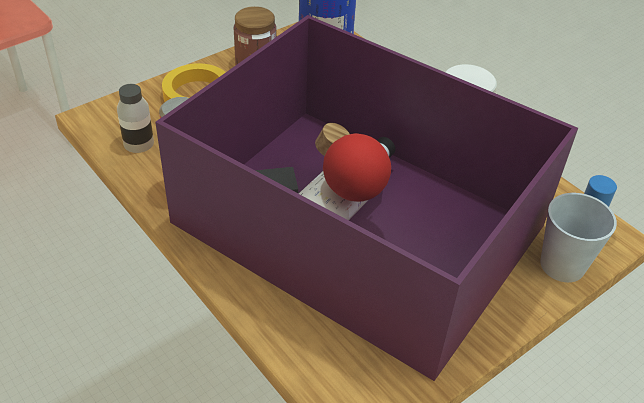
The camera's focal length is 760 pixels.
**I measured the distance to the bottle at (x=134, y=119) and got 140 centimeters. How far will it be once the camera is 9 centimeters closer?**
131 centimeters

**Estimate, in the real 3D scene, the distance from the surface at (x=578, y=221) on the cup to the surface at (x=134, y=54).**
298.8 centimeters

